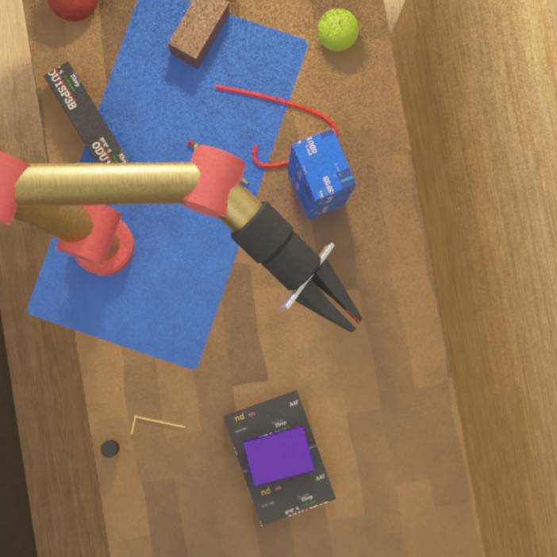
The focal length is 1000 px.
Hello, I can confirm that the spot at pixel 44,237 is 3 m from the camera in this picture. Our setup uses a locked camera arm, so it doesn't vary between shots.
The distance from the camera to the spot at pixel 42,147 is 3.03 m.
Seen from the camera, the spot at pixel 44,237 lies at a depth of 3 m.
